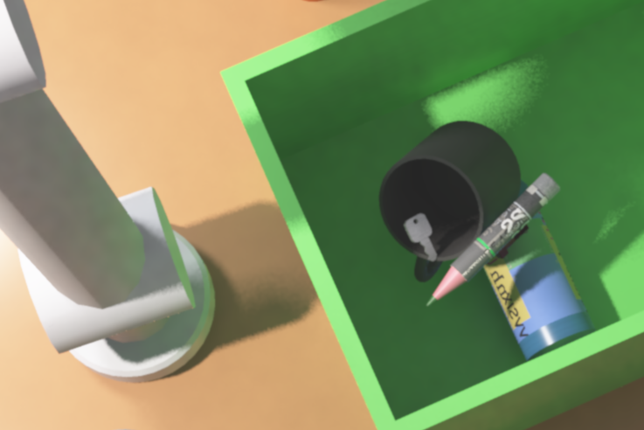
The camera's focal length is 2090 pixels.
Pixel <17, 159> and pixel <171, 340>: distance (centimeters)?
47 centimeters
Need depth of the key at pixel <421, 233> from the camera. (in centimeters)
158 centimeters
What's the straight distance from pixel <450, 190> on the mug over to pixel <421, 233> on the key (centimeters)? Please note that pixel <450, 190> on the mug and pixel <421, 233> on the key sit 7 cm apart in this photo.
7 centimeters
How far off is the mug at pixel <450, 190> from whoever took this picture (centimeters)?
151 centimeters
